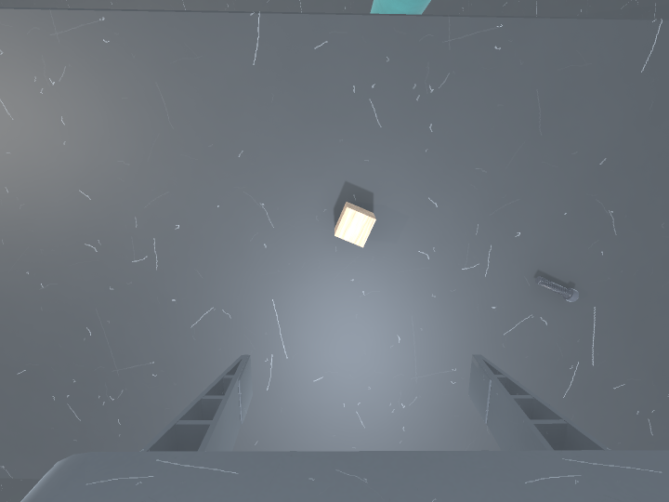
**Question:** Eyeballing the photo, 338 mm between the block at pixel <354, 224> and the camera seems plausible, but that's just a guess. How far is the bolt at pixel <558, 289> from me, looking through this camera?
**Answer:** Approximately 443 mm

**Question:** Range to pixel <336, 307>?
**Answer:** Approximately 467 mm

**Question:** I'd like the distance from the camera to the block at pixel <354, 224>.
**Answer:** Approximately 401 mm

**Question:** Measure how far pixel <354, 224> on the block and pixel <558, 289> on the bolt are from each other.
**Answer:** Approximately 257 mm

